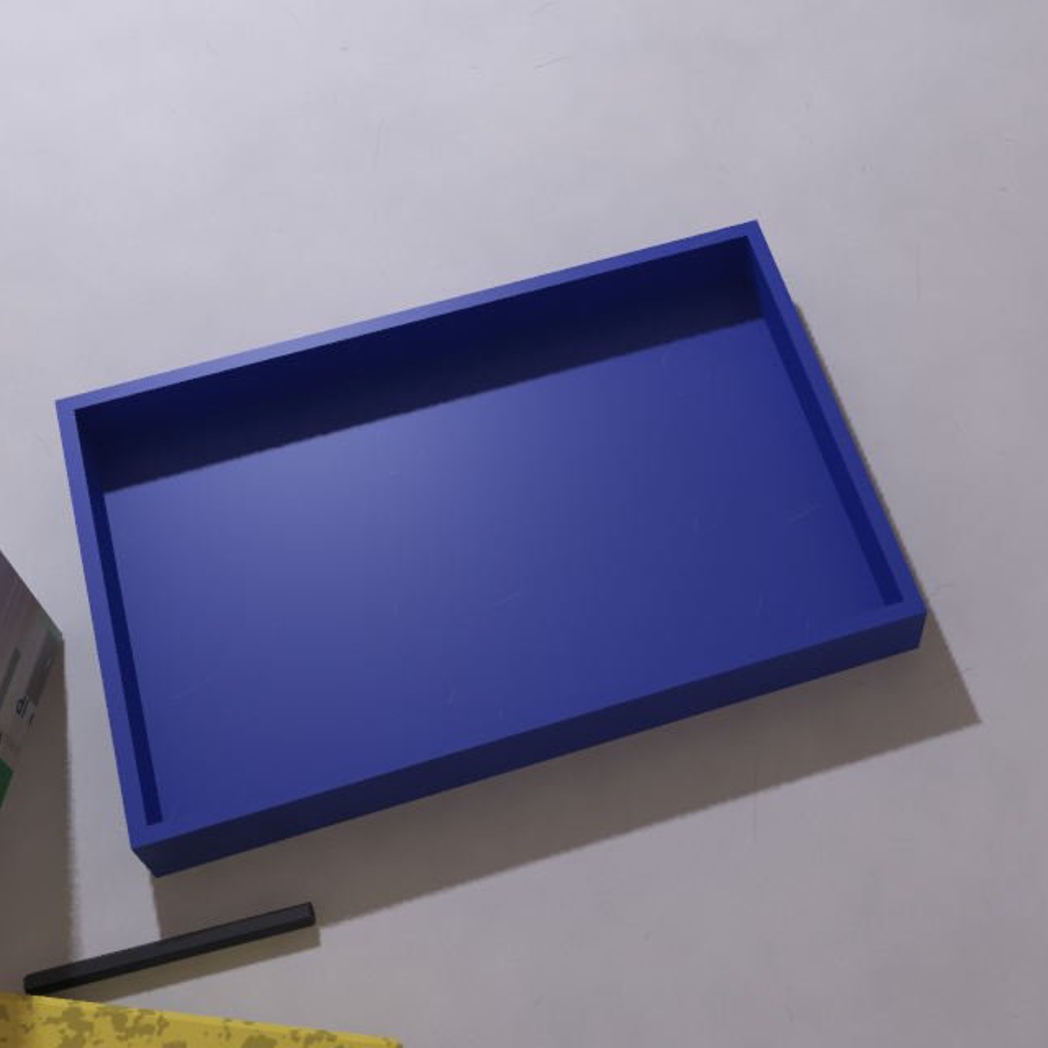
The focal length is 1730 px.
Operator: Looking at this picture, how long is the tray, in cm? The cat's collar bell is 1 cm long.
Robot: approximately 20.4 cm
